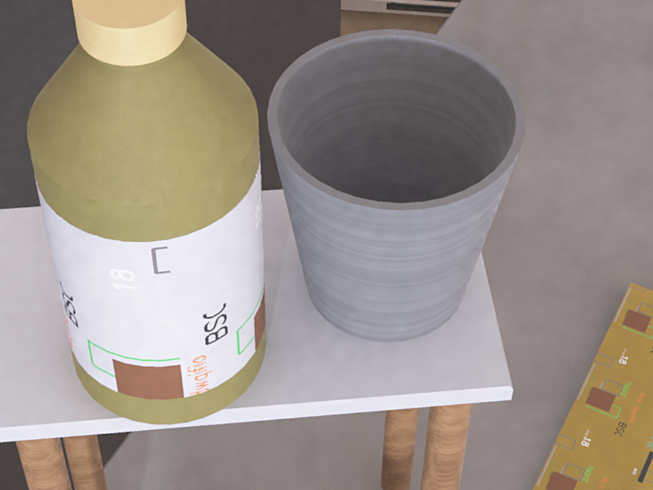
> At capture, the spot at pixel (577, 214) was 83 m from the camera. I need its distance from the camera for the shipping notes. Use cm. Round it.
I think there's been a mix-up: it looks like 83cm, not 83 m.
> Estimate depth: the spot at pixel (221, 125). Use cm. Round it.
About 41cm.
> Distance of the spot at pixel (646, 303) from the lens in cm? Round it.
I'd estimate 78cm.
